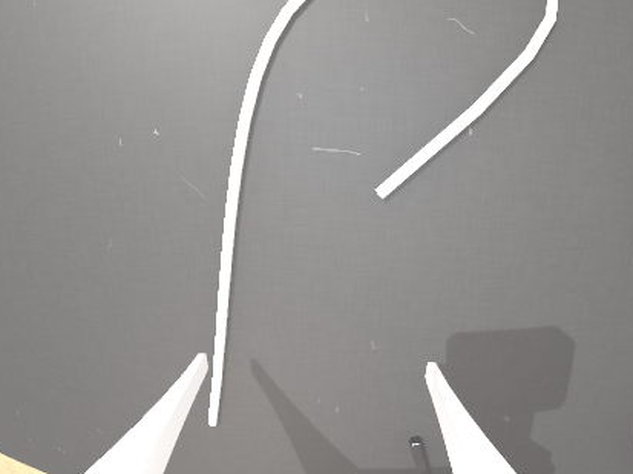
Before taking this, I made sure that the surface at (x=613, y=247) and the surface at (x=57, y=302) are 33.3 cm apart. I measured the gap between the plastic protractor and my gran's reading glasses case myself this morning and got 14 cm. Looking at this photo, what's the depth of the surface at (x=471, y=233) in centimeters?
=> 17.4 cm
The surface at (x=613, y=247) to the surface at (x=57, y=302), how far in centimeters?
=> 33.3 cm
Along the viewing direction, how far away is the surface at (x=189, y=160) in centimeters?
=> 17.8 cm
